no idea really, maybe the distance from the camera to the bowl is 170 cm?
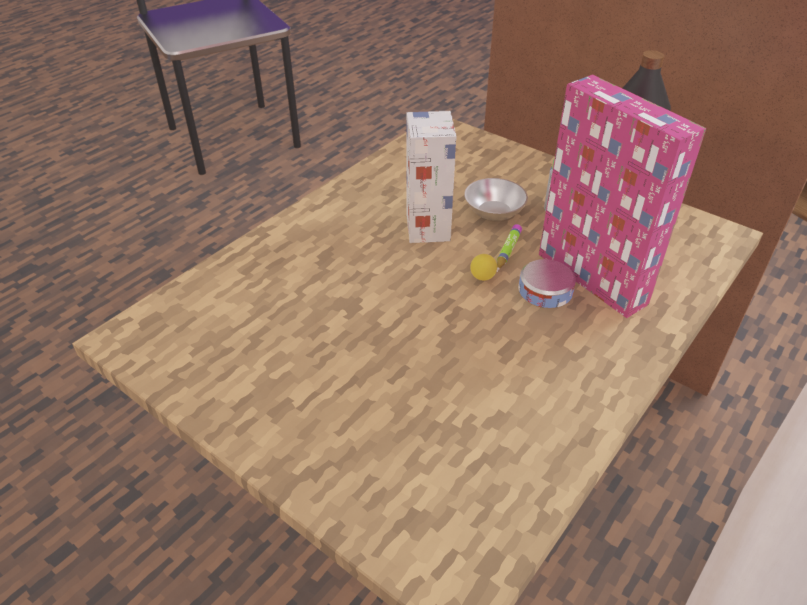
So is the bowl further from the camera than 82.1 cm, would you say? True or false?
True

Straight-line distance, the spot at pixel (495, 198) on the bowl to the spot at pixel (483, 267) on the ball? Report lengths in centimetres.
23.7 cm

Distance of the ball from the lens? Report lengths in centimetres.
109 cm

